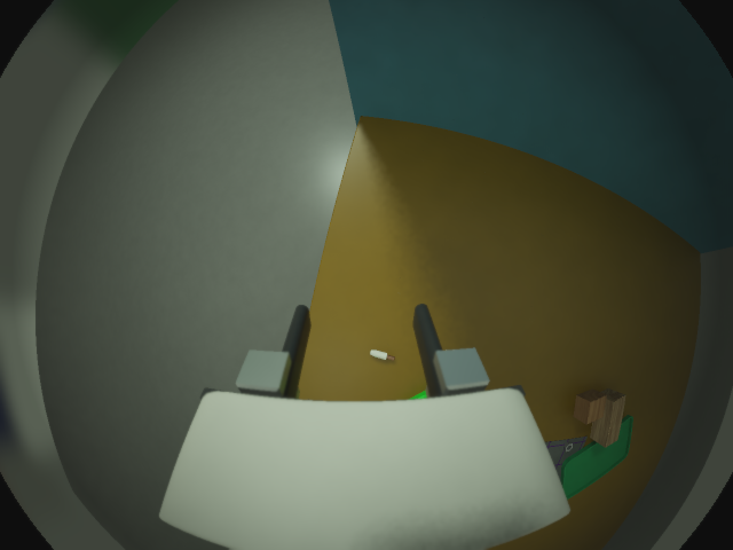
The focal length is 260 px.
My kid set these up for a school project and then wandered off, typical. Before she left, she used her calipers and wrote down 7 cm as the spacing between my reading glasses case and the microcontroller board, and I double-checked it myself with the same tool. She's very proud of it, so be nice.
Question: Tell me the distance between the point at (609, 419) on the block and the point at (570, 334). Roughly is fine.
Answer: Going straight from the point at (609, 419) on the block to the point at (570, 334) covers 18 cm.

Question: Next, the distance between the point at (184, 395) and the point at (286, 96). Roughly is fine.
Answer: The distance from the point at (184, 395) to the point at (286, 96) is 163 cm.

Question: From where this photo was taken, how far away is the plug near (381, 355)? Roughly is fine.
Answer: The range from the camera to the plug near (381, 355) is 32 cm.

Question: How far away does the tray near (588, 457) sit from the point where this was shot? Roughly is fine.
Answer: In camera coordinates, the tray near (588, 457) has a depth of 27 cm.

